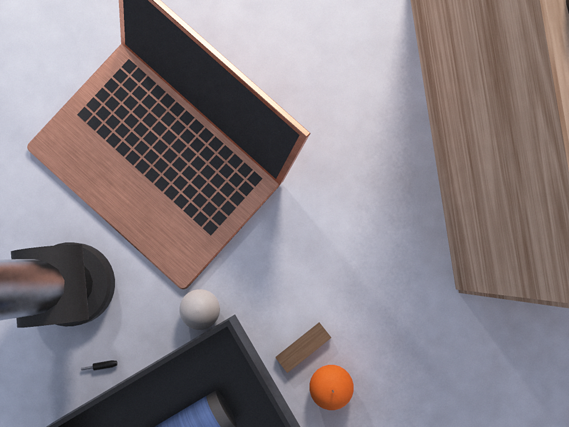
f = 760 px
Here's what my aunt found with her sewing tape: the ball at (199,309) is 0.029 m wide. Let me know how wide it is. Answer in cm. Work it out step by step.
Real span = 2.9 cm, as given
Answer: 2.9 cm
